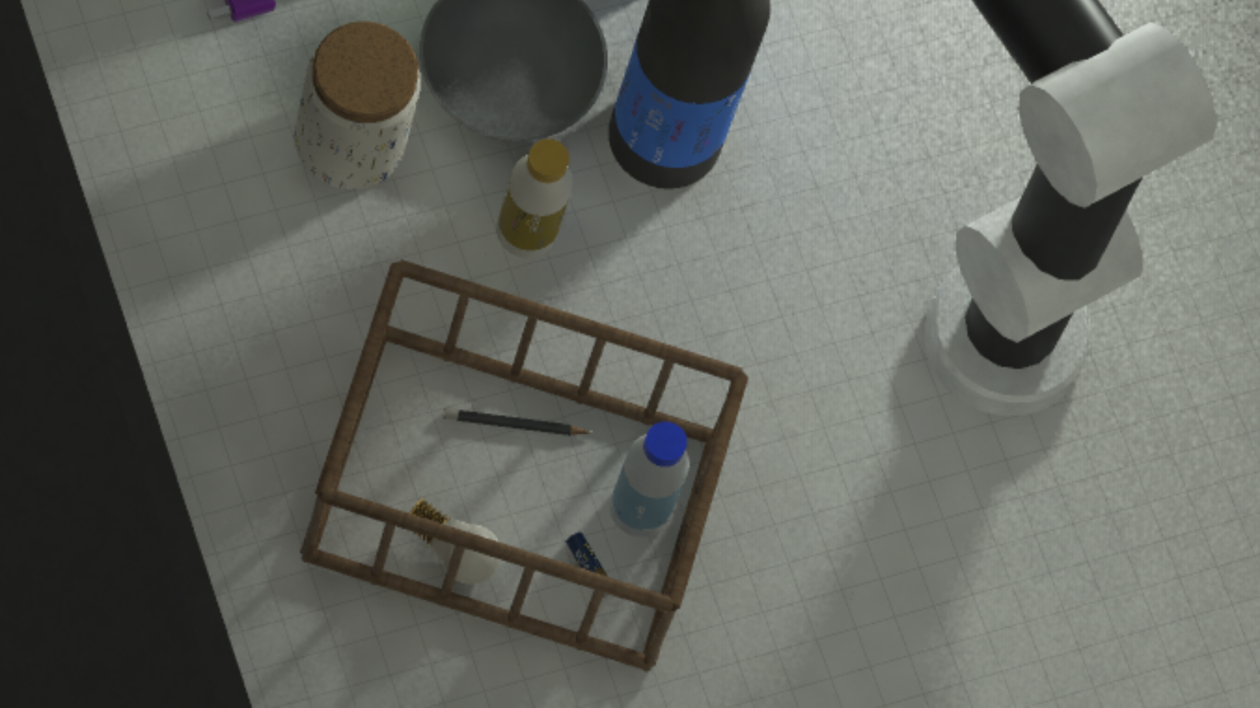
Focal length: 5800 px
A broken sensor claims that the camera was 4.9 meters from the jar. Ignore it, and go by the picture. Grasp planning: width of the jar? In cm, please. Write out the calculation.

Distance: about 428.2 cm
Edges: (303, 93), (413, 117)
Apparent size = sqrt((413 - 303)^2 + (117 - 93)^2) = 113 px
Real size = distance * apparent size / focal length = 428.2 * 113 / 5800 = 8.3 cm
